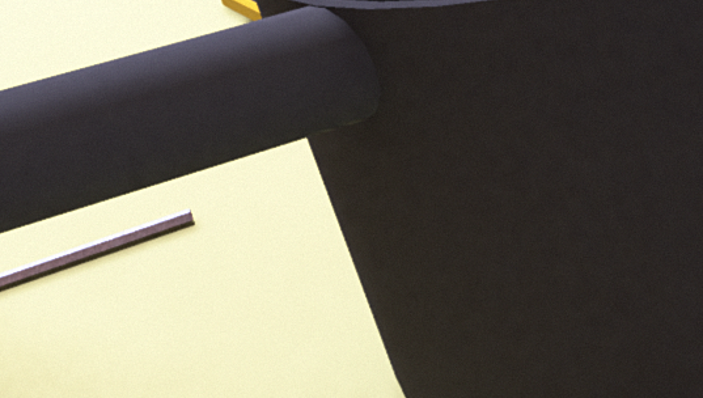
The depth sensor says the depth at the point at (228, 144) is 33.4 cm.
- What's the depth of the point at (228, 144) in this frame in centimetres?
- 33.4 cm
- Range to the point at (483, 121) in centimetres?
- approx. 33.6 cm
